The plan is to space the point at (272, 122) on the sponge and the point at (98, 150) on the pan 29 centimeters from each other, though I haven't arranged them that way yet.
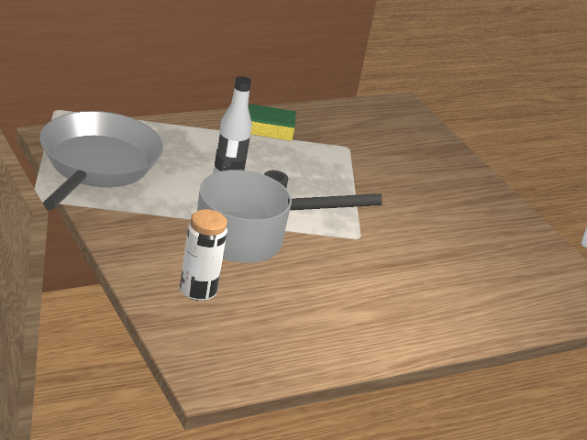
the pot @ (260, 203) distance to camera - 260 centimeters.
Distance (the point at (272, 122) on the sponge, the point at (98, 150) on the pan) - 38 centimeters.
